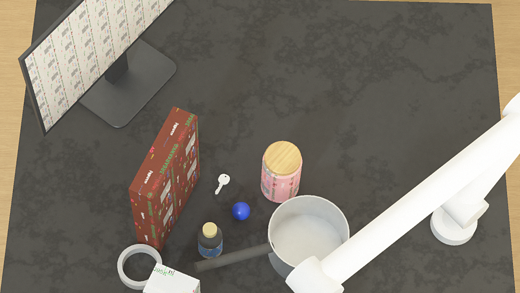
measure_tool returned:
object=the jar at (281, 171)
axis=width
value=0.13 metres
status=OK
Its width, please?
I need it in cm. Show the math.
Actual size ≈ 13.0 cm (from the question)
No estimate is needed, so the answer is 13.0 cm.
